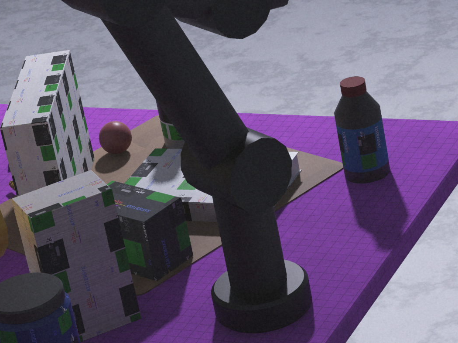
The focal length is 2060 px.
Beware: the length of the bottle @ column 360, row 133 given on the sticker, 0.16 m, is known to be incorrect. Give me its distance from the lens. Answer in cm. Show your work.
Real size ≈ 13.0 cm
Endpoints: (351, 76), (369, 182)
Size in pixels = √((369 - 351)² + (182 - 76)²) = 108 px
Depth = focal length · real size / size in pixels = 2060 · 13.0 / 108 = 248.0 cm
